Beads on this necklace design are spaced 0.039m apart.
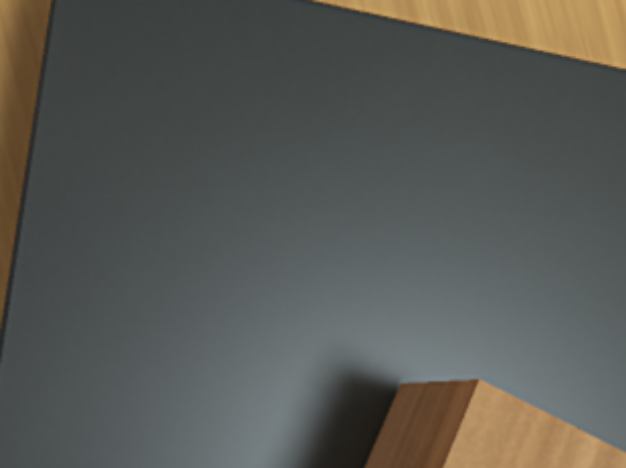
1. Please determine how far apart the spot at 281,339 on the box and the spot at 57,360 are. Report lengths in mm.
35 millimeters.
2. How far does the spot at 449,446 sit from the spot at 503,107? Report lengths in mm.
73 millimeters.
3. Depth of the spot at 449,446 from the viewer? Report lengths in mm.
137 millimeters.
